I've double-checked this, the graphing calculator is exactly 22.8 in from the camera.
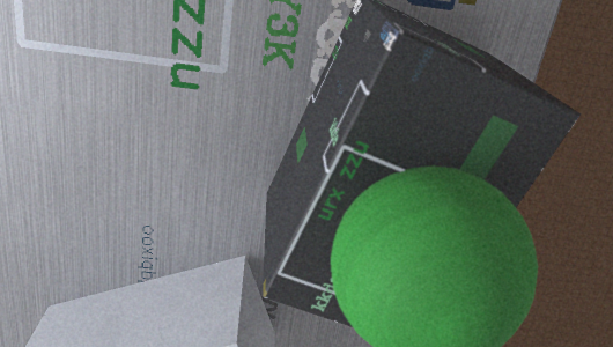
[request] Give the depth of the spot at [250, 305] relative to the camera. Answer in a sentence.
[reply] The distance between the lens and the spot at [250, 305] is 10.7 in.
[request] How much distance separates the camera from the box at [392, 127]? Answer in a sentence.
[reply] The box at [392, 127] sits 6.8 in from the camera.
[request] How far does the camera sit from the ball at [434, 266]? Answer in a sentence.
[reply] Along the camera's viewing axis, the ball at [434, 266] is 5.3 in out.
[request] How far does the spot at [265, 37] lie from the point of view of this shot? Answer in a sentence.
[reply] The depth of the spot at [265, 37] is 9.7 in.
